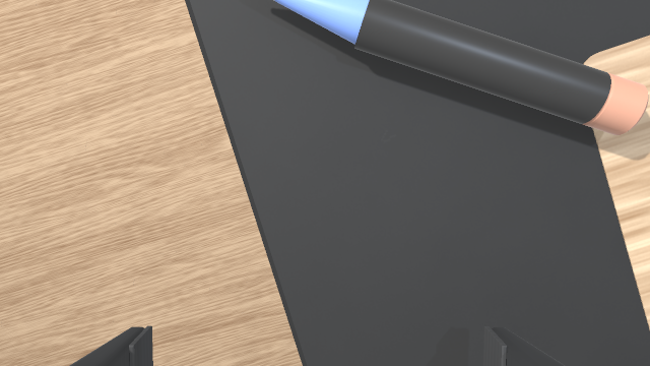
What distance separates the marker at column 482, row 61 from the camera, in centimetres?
13.7
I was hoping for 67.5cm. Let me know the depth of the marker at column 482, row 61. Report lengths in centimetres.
13.7
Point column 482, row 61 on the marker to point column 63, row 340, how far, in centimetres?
114.7
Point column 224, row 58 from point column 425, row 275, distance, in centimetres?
10.1
